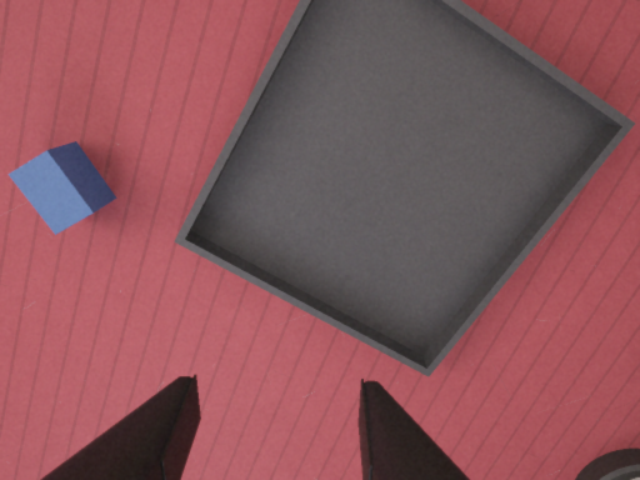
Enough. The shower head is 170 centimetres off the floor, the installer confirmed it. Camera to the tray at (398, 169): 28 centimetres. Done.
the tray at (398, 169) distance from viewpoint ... 28 centimetres.
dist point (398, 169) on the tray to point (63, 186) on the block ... 19 centimetres.
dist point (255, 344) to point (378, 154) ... 15 centimetres.
